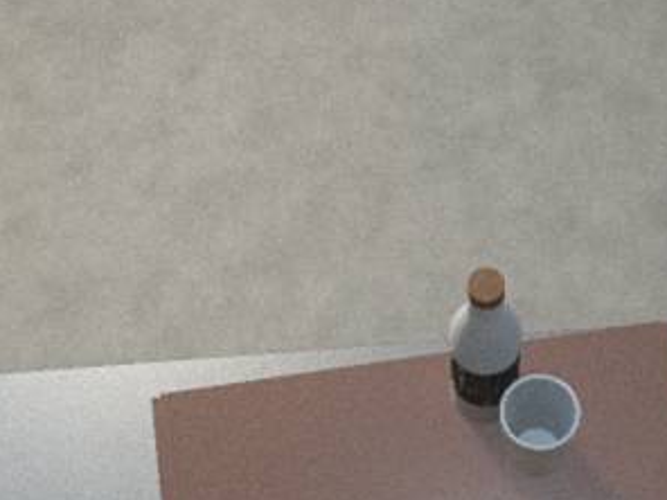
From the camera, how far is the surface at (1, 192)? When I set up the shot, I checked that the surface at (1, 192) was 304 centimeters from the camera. 304 centimeters
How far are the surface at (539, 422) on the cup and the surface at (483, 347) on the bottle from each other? Approximately 15 centimeters
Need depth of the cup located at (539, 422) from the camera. Approximately 174 centimeters
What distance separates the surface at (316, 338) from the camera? Approximately 290 centimeters
